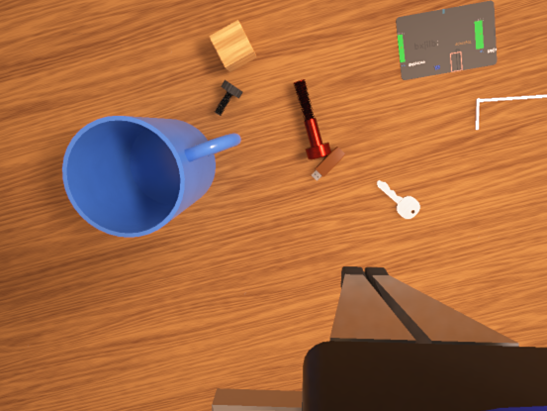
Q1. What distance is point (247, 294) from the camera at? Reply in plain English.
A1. Looks like 382 millimeters.

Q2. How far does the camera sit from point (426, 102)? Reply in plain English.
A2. It's 332 millimeters away.

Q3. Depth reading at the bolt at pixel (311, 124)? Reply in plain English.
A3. 326 millimeters.

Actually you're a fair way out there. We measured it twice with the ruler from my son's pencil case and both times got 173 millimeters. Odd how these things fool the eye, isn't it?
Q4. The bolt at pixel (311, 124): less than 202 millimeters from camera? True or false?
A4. True

